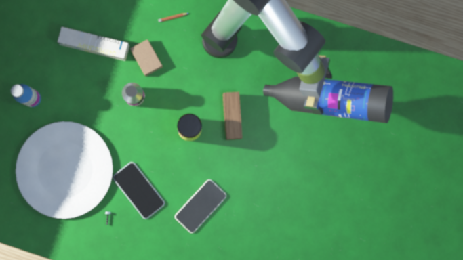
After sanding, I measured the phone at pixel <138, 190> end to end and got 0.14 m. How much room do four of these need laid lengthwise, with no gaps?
0.56 m

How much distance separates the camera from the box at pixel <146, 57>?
1.63 m

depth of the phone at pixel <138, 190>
1.61 m

